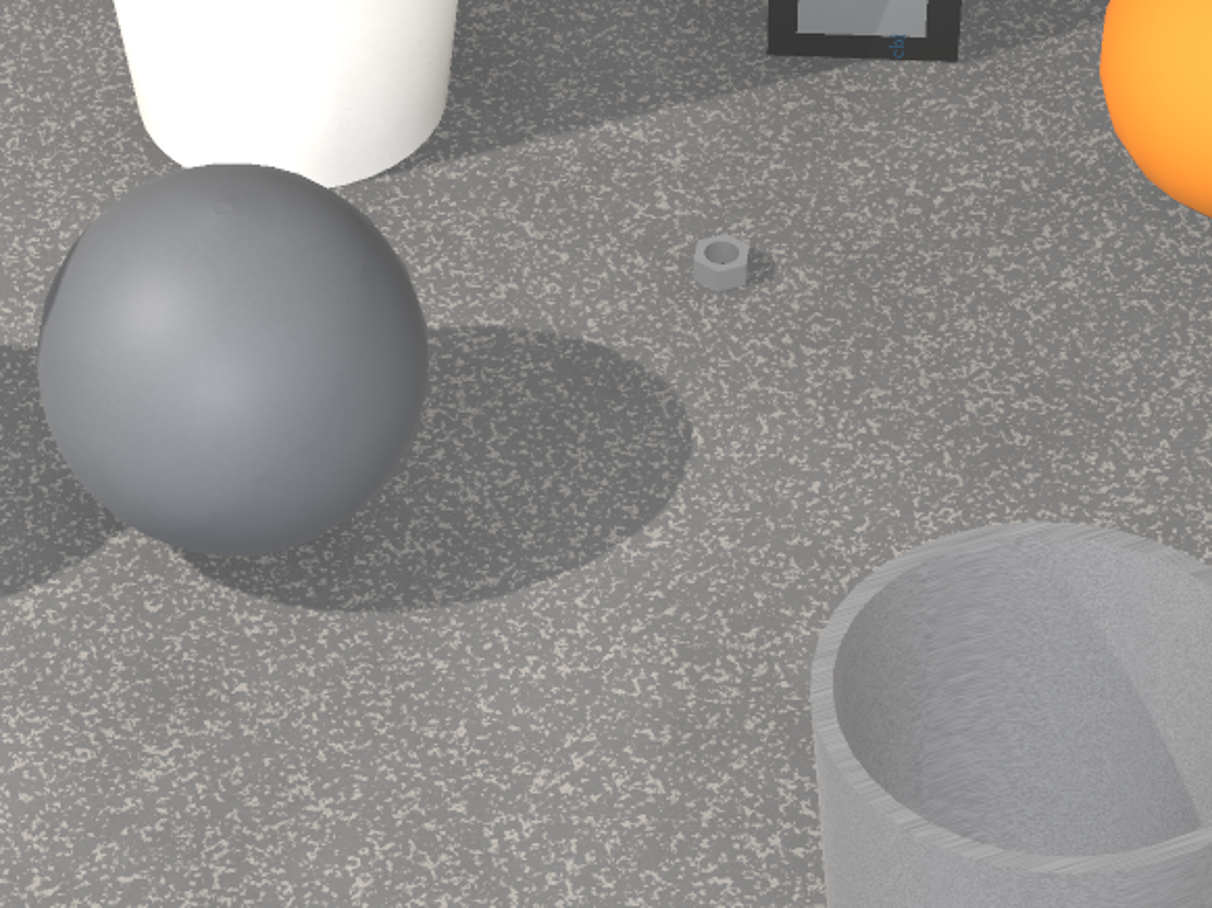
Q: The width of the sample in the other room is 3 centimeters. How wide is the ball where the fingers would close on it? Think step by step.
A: Depth ≈ 80.0 cm
Edges: (49, 420), (416, 298)
Apparent size = √((416 − 49)² + (420 − 298)²) = 387 px
Focal length ≈ 4790 px
True size = depth × apparent size ÷ focal length = 80.0 × 387 ÷ 4790 = 6.5 cm
